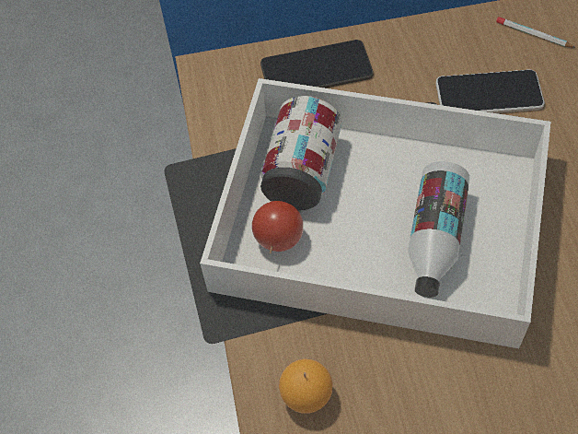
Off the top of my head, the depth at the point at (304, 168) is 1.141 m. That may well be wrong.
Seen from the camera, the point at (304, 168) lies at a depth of 1.142 m.
